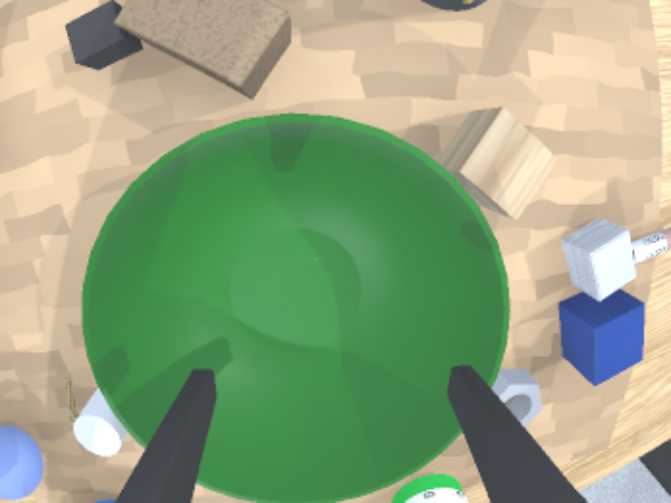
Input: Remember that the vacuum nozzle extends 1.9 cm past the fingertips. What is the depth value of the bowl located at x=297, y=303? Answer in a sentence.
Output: The distance between the lens and the bowl located at x=297, y=303 is 22.4 cm.
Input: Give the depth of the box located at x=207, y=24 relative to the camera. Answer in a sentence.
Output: The distance from the camera to the box located at x=207, y=24 is 14.1 cm.
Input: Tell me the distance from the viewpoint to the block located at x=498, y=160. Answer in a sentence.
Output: The range from the camera to the block located at x=498, y=160 is 18 cm.
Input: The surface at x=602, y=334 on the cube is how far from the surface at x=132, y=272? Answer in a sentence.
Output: The surface at x=602, y=334 on the cube and the surface at x=132, y=272 are 25.1 cm apart.
